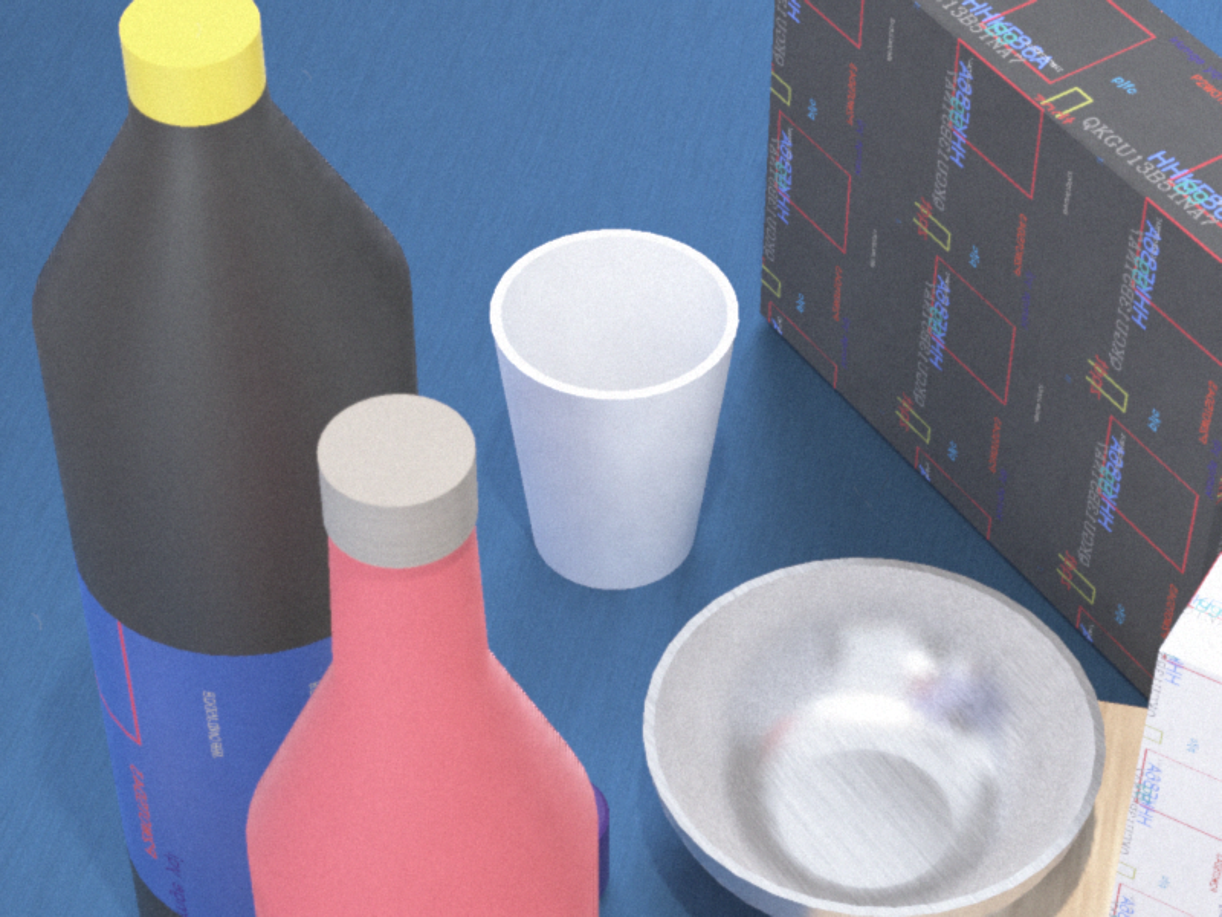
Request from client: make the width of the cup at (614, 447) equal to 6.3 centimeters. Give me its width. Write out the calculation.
Distance ≈ 92.5 cm
Endpoints: (513, 428), (724, 387)
Size in the image = √((724 − 513)² + (428 − 387)²) = 215 px
Focal length ≈ 3110 px
Real size = distance × size in the image ÷ focal length = 92.5 × 215 ÷ 3110 = 6.4 cm
